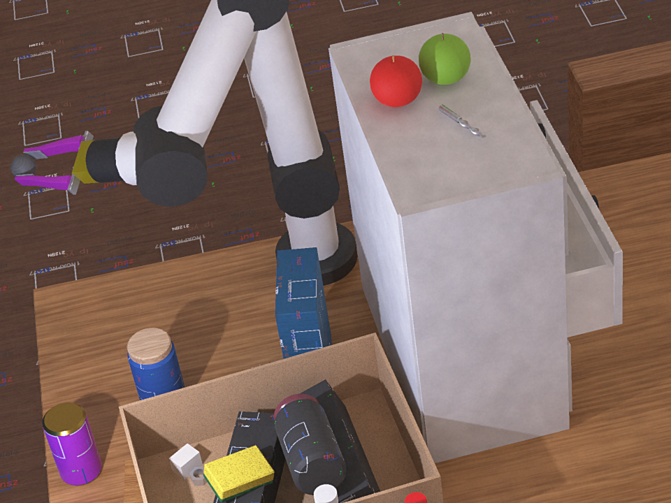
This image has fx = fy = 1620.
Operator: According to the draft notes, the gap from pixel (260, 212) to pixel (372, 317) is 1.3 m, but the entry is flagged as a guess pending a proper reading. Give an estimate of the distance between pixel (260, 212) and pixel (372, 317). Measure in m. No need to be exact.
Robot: 1.7 m
